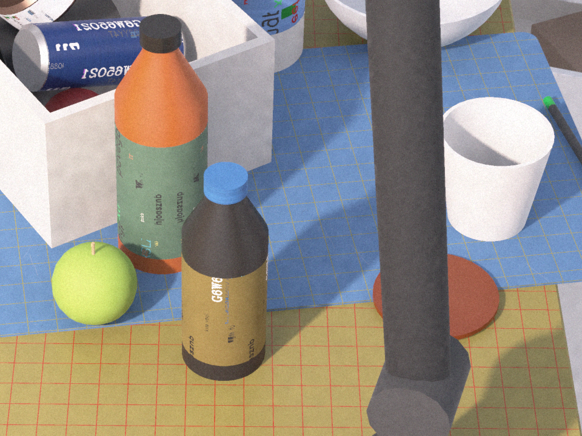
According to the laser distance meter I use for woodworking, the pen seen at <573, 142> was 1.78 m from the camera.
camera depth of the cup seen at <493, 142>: 1.71 m
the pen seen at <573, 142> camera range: 1.78 m
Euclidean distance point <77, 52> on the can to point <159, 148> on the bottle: 0.17 m
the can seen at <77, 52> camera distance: 1.71 m
